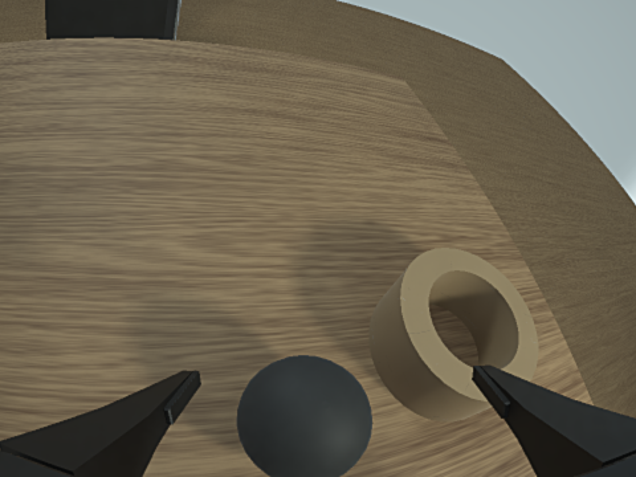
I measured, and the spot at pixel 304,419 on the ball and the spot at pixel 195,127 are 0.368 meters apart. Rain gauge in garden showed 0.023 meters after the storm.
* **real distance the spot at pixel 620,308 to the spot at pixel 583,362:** 0.974 meters
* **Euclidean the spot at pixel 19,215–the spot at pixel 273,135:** 0.314 meters
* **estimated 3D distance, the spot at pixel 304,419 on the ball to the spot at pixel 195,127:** 0.368 meters
